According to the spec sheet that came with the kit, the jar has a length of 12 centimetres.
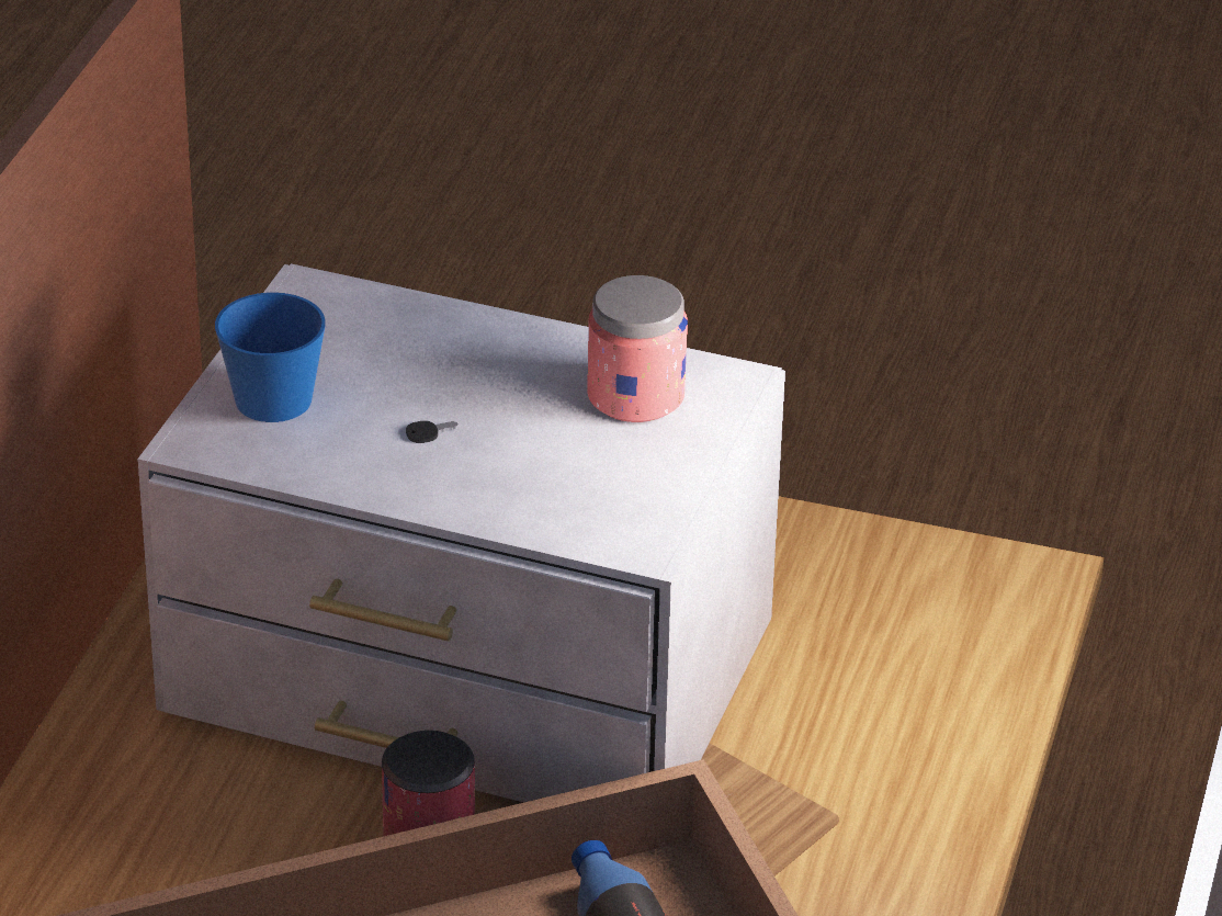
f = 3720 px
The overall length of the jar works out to 12 centimetres.
